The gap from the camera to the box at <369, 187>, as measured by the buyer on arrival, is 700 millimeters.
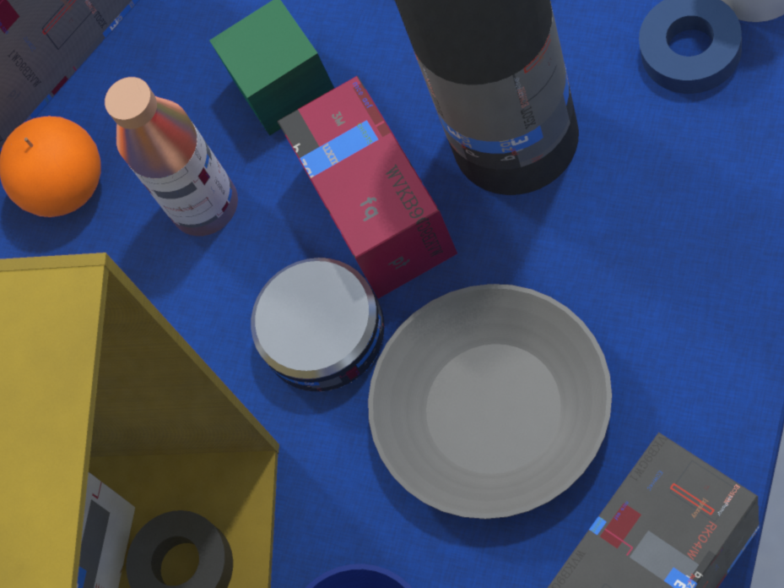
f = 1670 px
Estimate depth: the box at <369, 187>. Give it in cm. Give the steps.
Distance from the camera ≈ 70.0 cm (from the question)
There's nothing to calculate: the depth is 70.0 cm.
